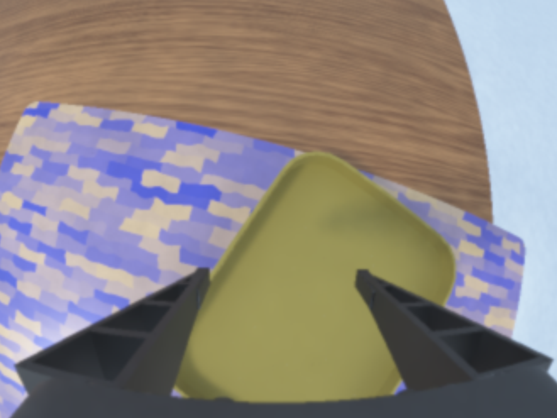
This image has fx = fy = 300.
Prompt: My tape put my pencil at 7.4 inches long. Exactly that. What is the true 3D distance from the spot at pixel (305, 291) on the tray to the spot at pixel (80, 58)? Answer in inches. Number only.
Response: 15.4

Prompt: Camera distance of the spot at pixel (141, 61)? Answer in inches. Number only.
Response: 11.8

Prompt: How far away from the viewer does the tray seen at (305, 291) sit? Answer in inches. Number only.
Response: 10.2

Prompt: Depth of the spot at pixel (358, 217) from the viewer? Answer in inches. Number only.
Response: 11

